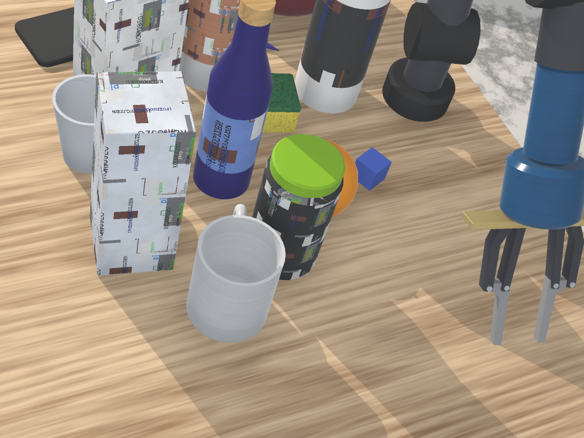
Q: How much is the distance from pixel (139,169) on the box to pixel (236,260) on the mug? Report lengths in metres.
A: 0.155 m.
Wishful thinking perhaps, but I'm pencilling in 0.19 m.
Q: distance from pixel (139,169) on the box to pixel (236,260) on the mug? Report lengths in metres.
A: 0.155 m.
